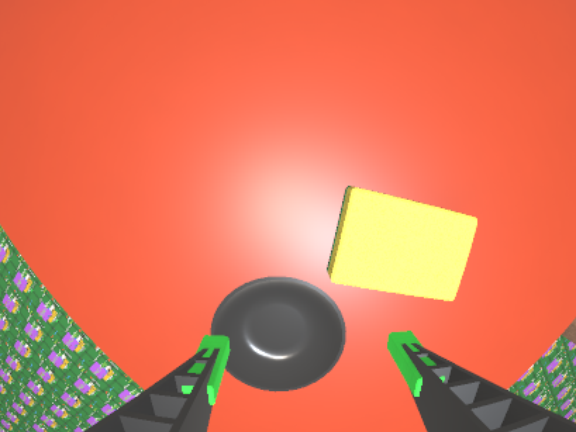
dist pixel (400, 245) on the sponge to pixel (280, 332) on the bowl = 12.3 cm
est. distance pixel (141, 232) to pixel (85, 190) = 6.7 cm
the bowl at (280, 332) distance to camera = 26.2 cm
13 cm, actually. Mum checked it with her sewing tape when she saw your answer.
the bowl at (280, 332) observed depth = 13 cm
